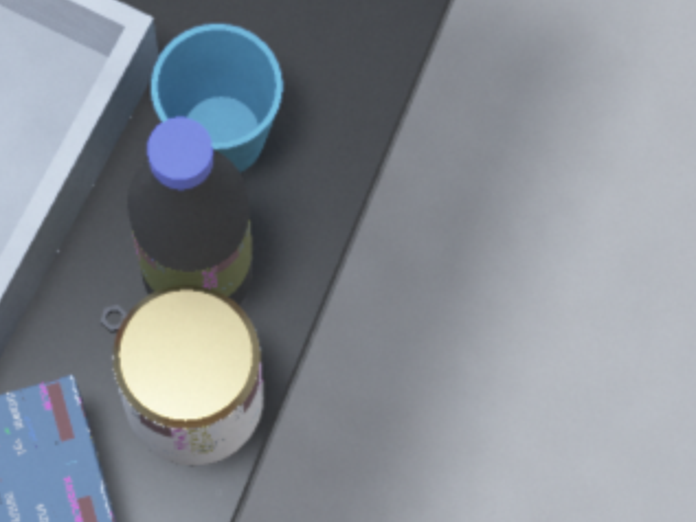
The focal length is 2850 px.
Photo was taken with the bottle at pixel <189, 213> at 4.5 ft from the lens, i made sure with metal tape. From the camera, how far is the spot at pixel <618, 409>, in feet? Roughly 7.1 ft
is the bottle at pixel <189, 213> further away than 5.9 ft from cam No
